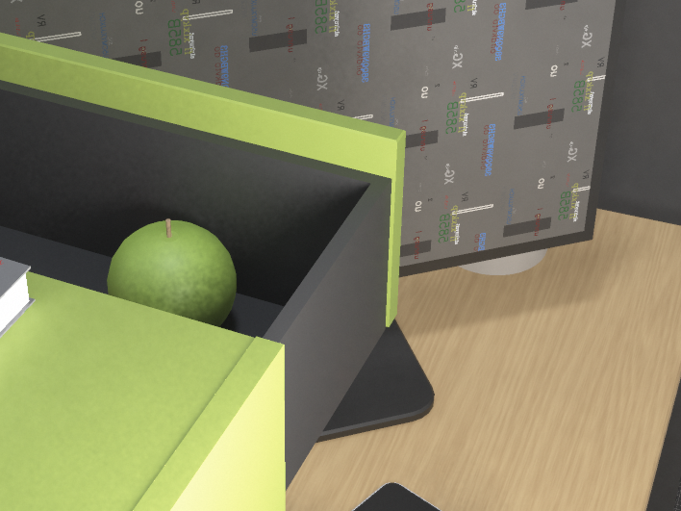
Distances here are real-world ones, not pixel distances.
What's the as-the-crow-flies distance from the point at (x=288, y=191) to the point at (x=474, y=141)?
approximately 37.6 centimetres
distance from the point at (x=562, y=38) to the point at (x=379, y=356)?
approximately 29 centimetres
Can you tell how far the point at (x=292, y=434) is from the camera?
approximately 75.5 centimetres
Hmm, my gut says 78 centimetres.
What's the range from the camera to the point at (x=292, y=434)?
approximately 75.5 centimetres
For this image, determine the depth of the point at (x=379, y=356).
approximately 125.8 centimetres
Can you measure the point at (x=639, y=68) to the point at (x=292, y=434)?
approximately 78.5 centimetres
